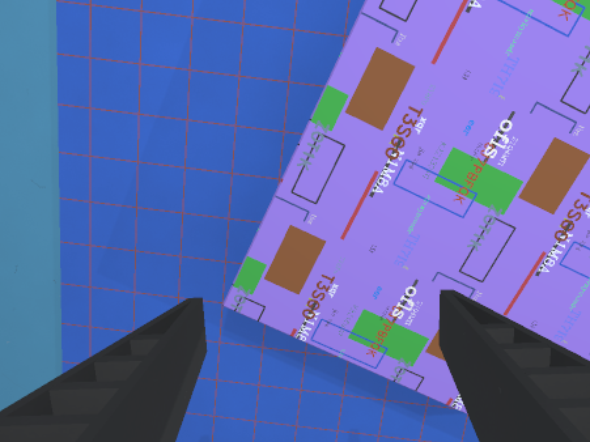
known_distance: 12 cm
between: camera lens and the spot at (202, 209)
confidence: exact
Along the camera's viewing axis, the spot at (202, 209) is 12 cm out.
